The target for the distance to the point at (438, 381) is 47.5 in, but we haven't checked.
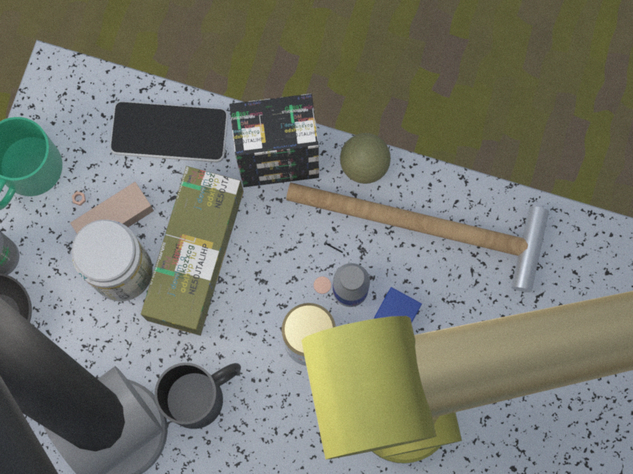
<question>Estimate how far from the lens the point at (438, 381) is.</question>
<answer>around 42.2 in</answer>
